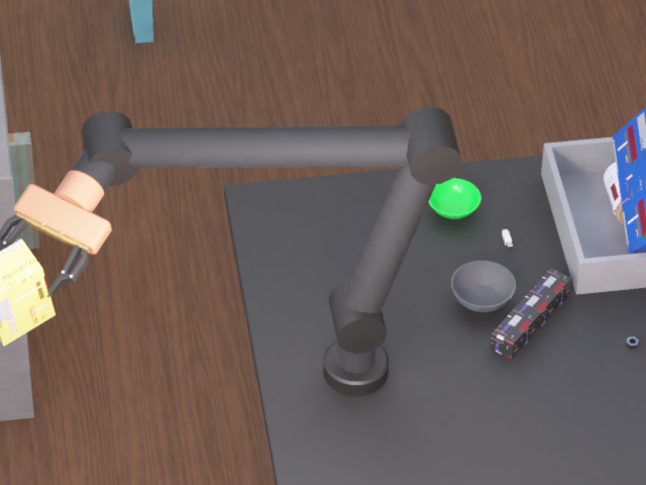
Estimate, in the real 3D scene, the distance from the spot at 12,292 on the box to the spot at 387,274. ~0.6 meters
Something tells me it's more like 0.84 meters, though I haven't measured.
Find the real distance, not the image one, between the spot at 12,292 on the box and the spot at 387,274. roughly 0.6 meters
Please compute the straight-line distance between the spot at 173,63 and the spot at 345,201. About 1.72 meters, straight-line.
